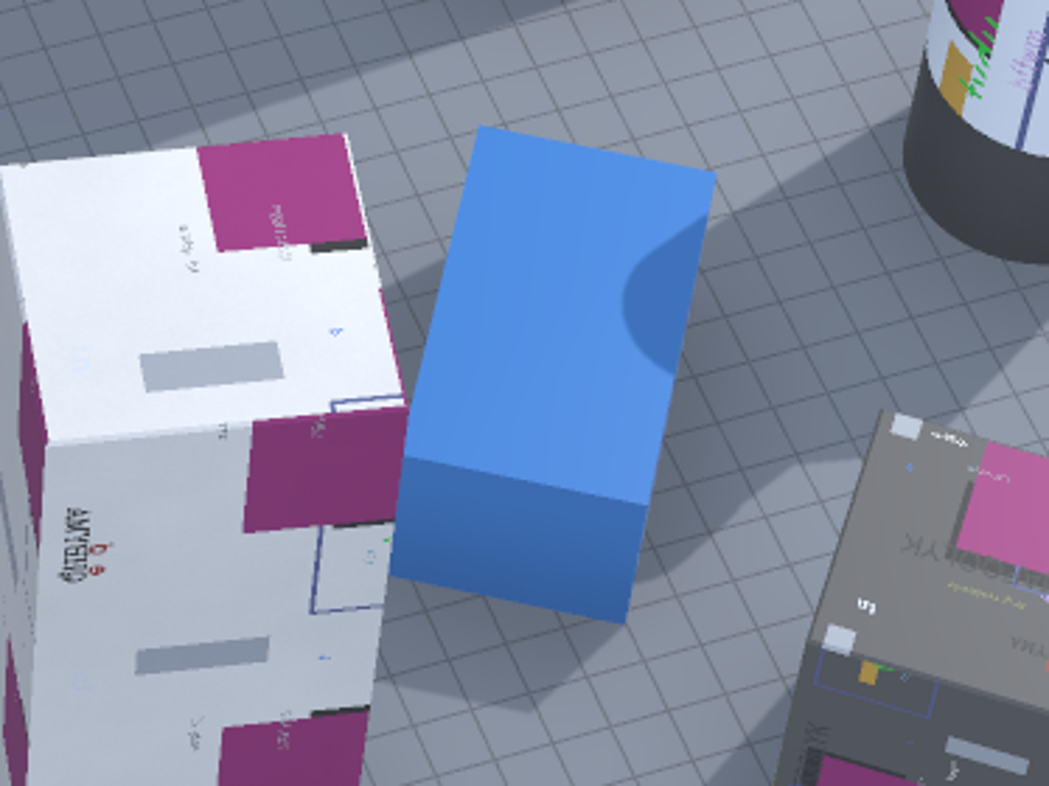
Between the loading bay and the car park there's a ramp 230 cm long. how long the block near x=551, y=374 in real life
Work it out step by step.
Distance ~ 137.5 cm
Endpoints: (501, 596), (593, 151)
Size in the image = sqrt((593 - 501)**2 + (596 - 151)**2) = 454 px
Focal length ~ 6120 px
Actual size = distance * size in the image / focal length = 137.5 * 454 / 6120 = 10.2 cm
